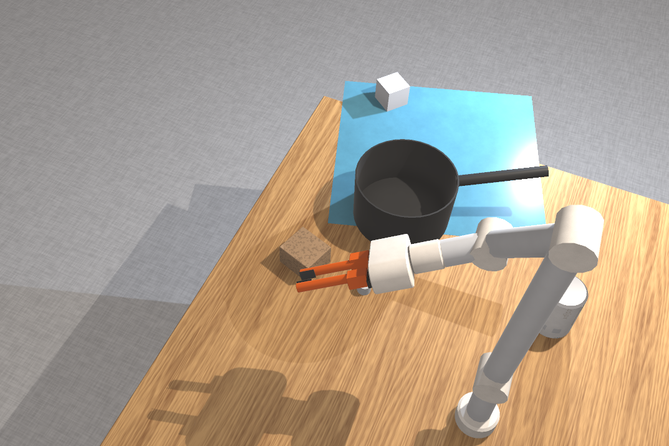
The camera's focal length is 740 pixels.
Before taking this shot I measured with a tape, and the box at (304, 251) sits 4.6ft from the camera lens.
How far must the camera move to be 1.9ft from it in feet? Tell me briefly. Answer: It works out to 2.7ft.
